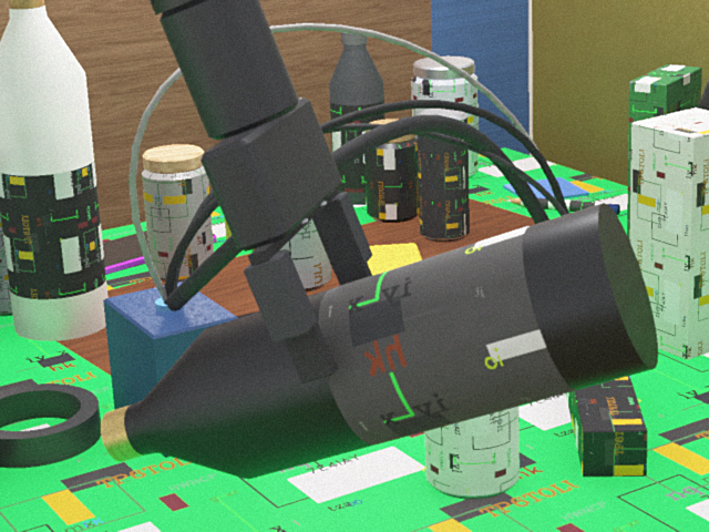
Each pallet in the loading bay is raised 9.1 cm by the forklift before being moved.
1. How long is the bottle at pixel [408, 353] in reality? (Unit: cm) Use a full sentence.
The longest visible dimension of the bottle at pixel [408, 353] is 31.5 cm.
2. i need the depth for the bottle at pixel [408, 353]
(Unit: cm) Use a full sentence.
In camera coordinates, the bottle at pixel [408, 353] has a depth of 76.8 cm.
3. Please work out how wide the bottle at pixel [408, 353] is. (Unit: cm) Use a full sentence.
The physical width of the bottle at pixel [408, 353] comes out to 8.5 cm.
